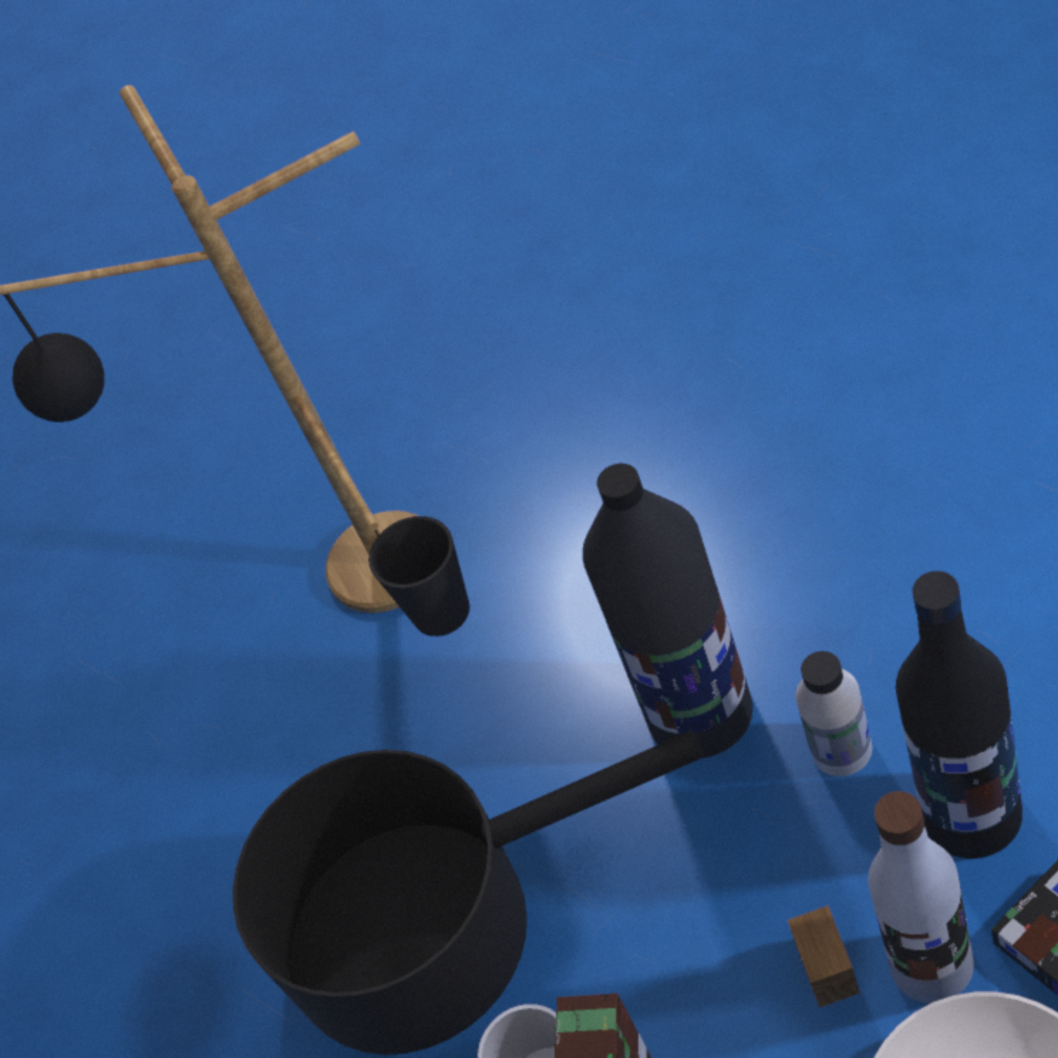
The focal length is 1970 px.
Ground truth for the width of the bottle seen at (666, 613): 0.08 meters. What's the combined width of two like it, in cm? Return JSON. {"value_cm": 16}
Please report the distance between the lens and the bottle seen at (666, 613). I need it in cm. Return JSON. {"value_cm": 135}
